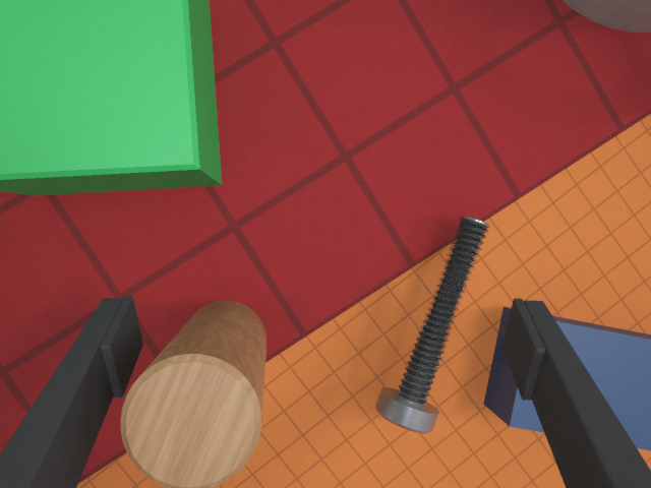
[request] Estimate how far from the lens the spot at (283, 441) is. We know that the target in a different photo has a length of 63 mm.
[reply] 188 mm.
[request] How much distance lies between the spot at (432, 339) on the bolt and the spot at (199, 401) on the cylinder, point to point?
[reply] 89 mm.
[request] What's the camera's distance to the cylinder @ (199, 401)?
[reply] 106 mm.
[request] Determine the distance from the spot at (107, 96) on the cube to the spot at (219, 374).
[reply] 64 mm.
